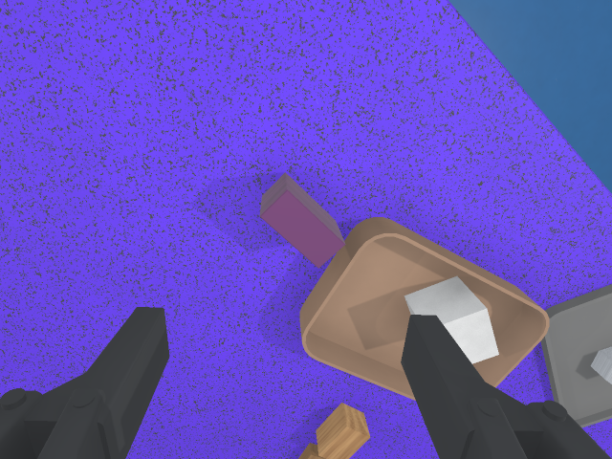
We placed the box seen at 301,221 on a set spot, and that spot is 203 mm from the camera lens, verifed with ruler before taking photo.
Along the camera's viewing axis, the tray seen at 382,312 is 277 mm out.
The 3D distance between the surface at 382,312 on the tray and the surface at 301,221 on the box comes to 117 mm.
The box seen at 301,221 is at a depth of 203 mm.
